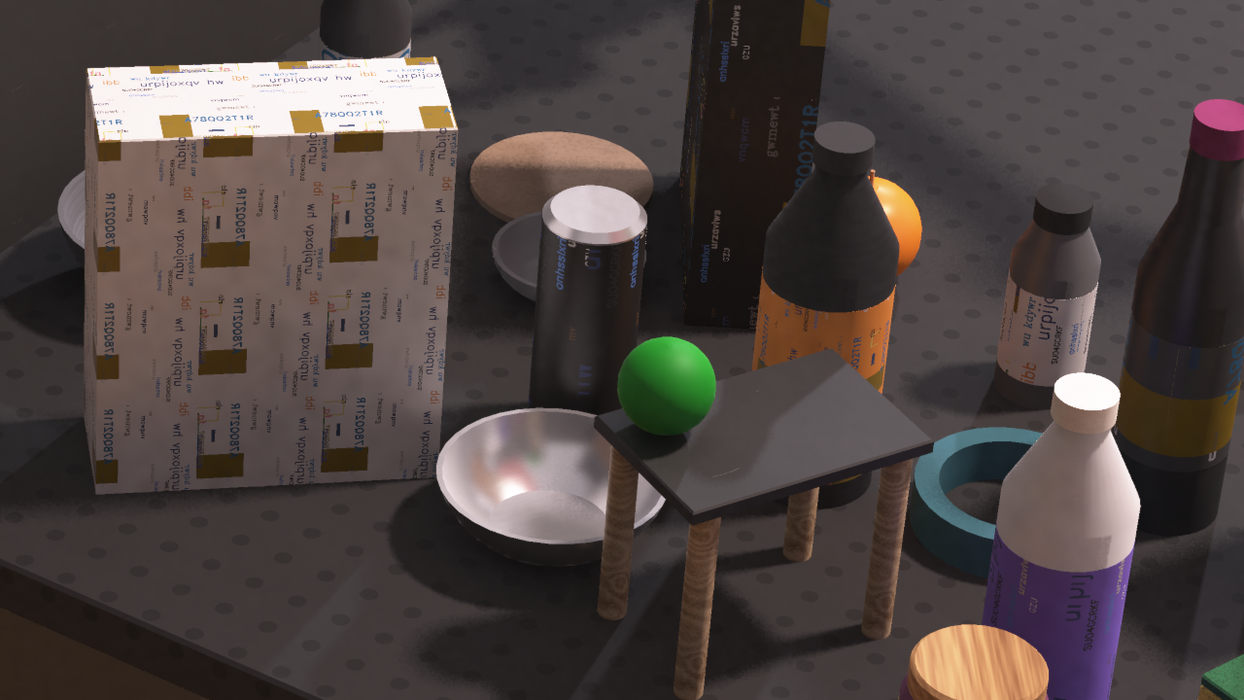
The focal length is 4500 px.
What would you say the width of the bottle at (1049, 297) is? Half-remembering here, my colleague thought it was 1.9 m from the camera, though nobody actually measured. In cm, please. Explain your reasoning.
Depth ≈ 234.7 cm
Endpoints: (1006, 289), (1094, 302)
Span in pixels = sqrt((1094 - 1006)^2 + (302 - 289)^2) = 89 px
True span = depth * span in pixels / focal length = 234.7 * 89 / 4500 = 4.6 cm
